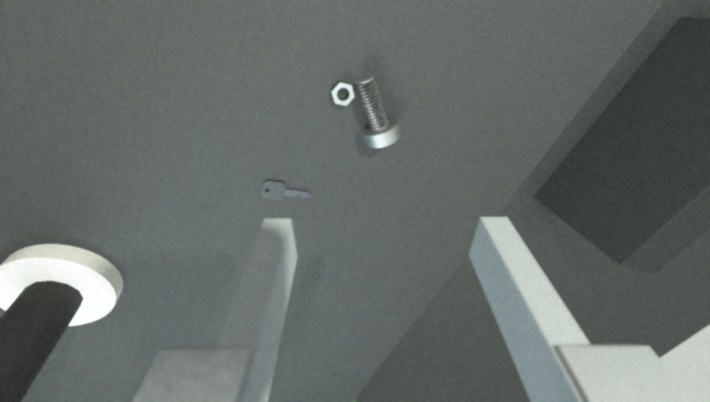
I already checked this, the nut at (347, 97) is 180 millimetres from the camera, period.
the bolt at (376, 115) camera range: 178 millimetres.
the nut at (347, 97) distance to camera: 180 millimetres.
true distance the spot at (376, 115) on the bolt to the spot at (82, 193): 183 millimetres.
